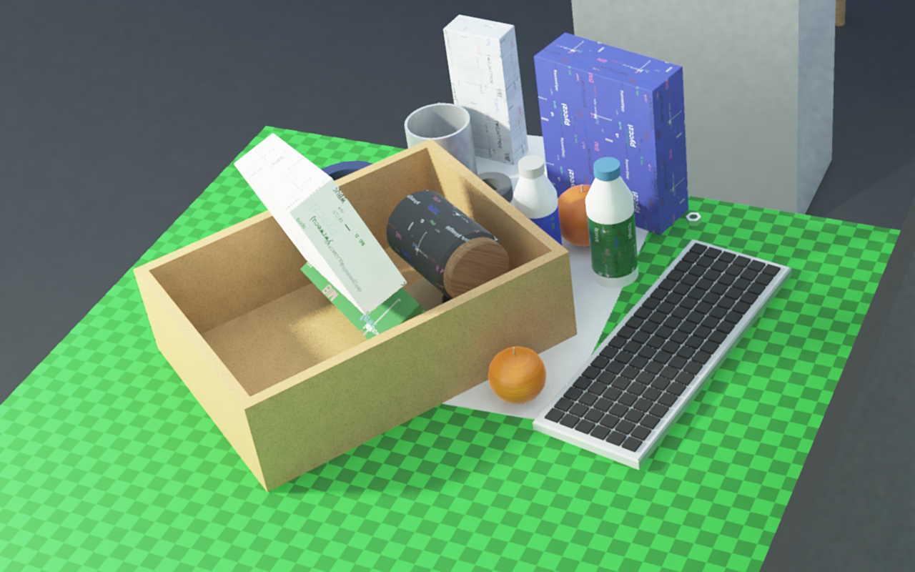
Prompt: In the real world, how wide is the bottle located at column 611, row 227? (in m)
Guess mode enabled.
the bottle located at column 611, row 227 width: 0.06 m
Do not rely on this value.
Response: 0.05 m.

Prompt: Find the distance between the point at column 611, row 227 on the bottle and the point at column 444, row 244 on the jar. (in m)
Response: 0.2 m.

